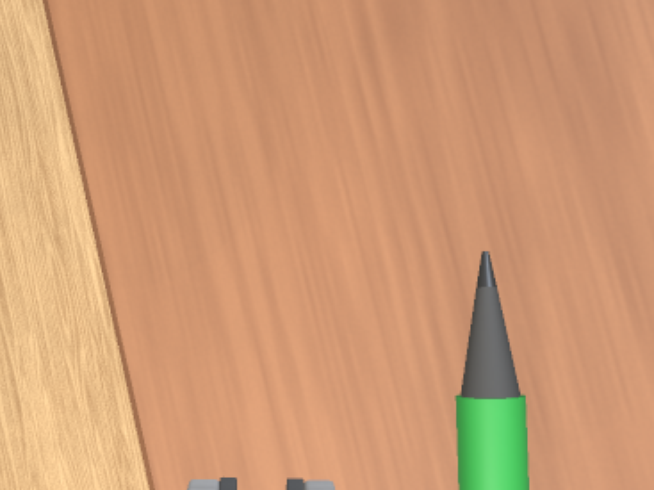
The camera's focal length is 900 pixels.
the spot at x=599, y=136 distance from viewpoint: 149 mm
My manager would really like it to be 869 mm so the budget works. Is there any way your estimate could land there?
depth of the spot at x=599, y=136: 149 mm
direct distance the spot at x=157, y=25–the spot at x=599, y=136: 81 mm
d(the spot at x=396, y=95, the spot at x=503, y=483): 66 mm
